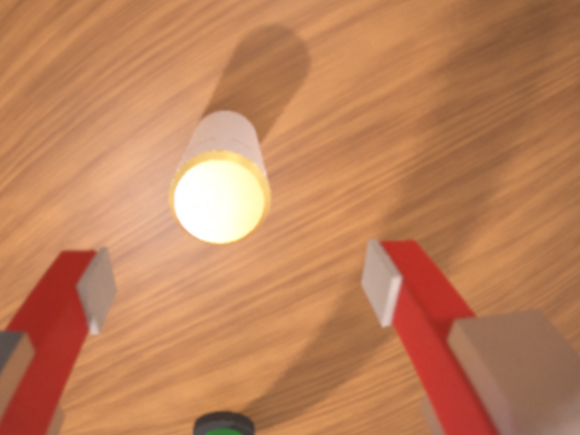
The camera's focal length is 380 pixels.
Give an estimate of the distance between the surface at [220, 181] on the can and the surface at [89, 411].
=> 46.8 centimetres
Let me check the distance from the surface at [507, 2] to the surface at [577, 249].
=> 33.7 centimetres
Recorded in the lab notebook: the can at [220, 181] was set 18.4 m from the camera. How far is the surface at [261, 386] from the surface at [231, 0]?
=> 42.5 centimetres
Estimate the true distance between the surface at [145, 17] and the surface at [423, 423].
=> 66.7 centimetres
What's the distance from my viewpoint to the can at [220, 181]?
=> That 18.4 m doesn't fit this picture. I'd estimate 18.4 centimetres.
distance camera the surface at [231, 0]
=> 26 centimetres
